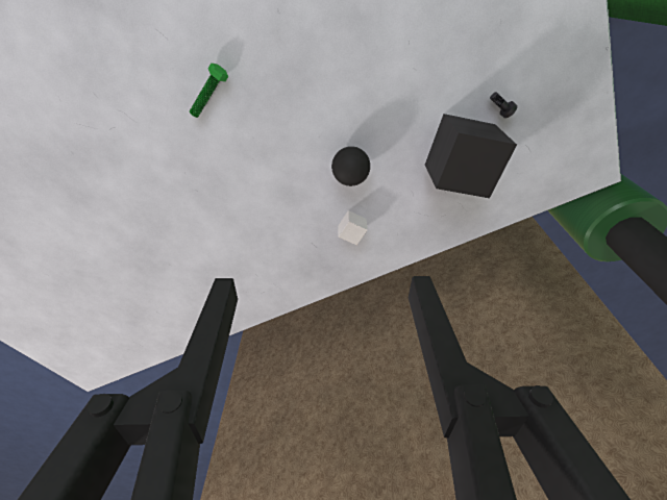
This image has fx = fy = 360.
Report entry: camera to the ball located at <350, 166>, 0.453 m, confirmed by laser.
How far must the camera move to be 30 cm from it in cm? 15.3 cm
